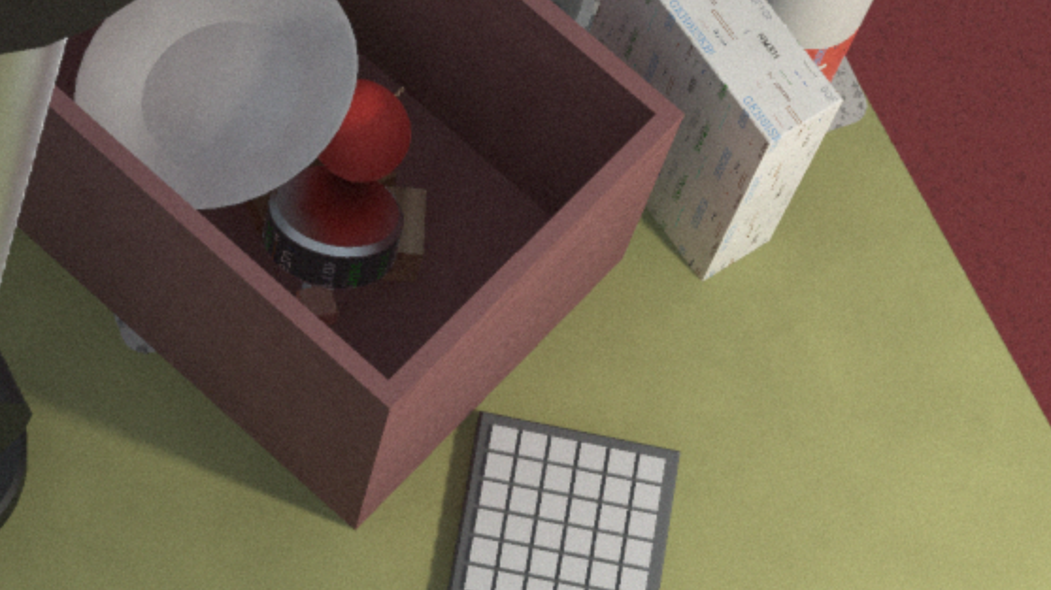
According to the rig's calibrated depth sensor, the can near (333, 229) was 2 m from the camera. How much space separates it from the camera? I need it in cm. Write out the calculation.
Distance from the camera = 200.0 cm (from the question)
There's nothing to calculate: the depth is 200.0 cm.
